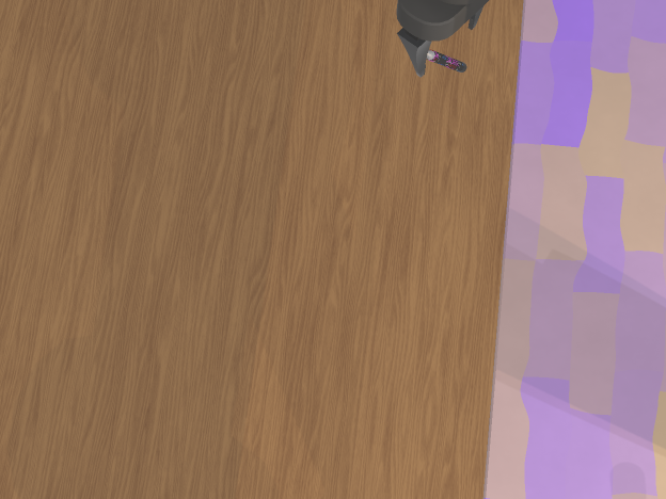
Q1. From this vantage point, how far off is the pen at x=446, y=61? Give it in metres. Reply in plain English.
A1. Along the camera's viewing axis, the pen at x=446, y=61 is 2.61 m out.

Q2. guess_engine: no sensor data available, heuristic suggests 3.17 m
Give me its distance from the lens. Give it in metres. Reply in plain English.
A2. The pen at x=446, y=61 sits 2.61 m from the camera.

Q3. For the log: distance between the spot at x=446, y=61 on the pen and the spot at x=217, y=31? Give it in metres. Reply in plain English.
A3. Between the spot at x=446, y=61 on the pen and the spot at x=217, y=31, the distance is 1.36 m.

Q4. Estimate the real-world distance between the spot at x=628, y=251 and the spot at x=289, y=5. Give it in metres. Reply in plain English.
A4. The spot at x=628, y=251 and the spot at x=289, y=5 are 1.15 m apart.

